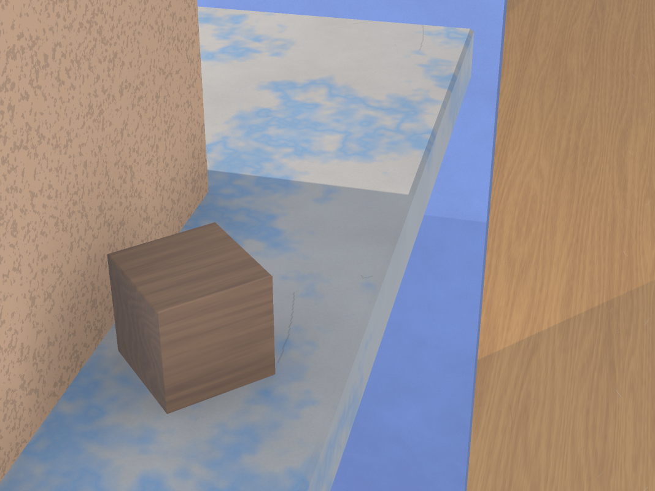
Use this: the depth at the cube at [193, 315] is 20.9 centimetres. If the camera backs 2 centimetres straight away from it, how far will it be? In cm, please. That would be 22.9 centimetres.
